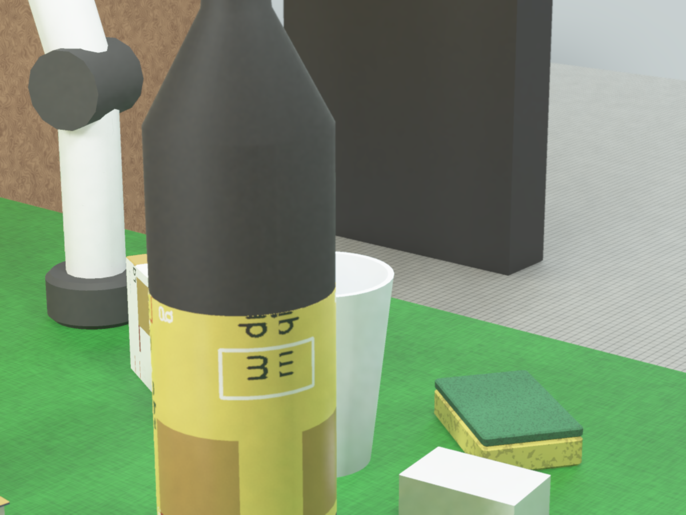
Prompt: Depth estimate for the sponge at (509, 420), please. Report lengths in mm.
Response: 916 mm

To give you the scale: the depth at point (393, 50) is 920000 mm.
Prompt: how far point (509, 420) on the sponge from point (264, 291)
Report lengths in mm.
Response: 267 mm

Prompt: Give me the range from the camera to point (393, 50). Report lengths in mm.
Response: That 920000 mm doesn't fit this picture. I'd estimate 3544 mm.

